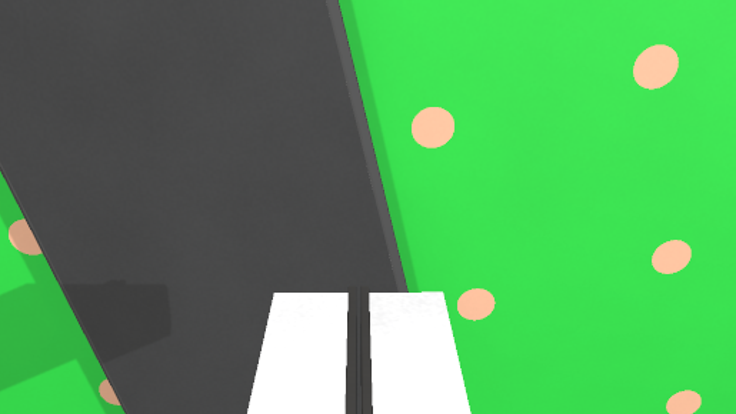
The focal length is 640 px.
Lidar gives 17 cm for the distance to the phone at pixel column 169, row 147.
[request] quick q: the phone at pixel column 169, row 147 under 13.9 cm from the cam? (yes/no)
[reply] No
